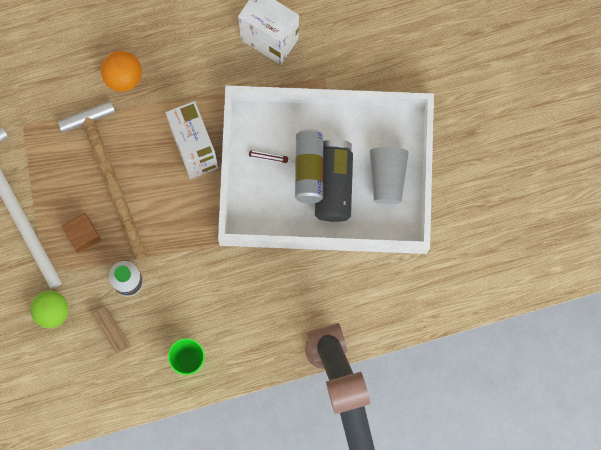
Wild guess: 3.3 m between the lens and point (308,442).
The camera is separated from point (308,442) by 3.76 m.
